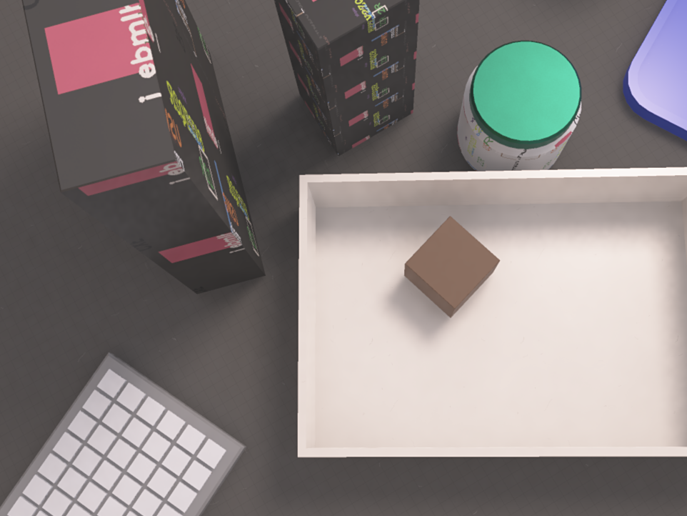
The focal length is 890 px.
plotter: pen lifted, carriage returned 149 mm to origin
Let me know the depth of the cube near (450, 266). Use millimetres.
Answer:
653 mm
